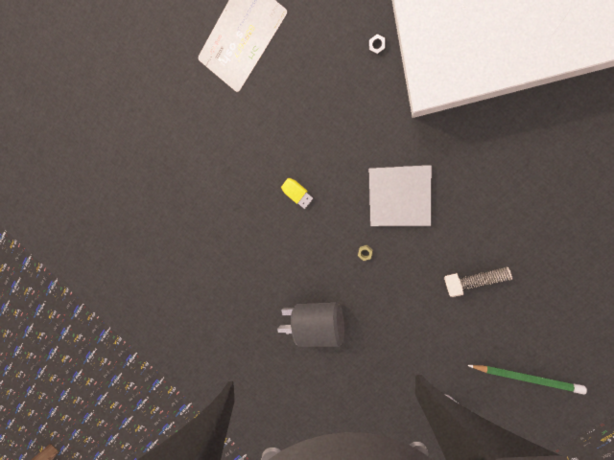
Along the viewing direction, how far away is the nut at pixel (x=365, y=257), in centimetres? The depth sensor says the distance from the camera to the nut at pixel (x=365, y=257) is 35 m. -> That 35 m doesn't fit this picture. I'd estimate 35 centimetres.
